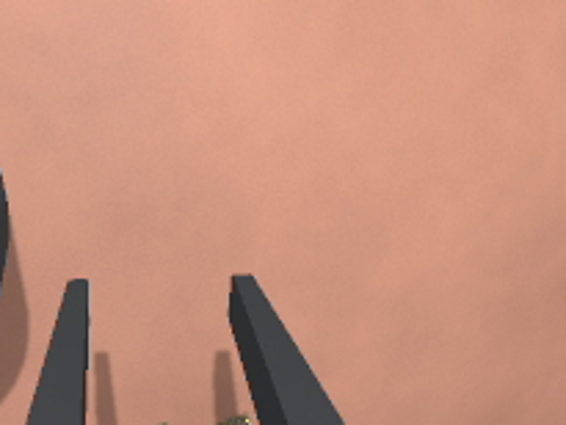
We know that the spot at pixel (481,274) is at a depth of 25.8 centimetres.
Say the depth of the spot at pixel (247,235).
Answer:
approx. 21.3 centimetres
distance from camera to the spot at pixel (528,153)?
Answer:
approx. 24.1 centimetres
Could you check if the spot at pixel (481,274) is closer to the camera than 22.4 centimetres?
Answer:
no
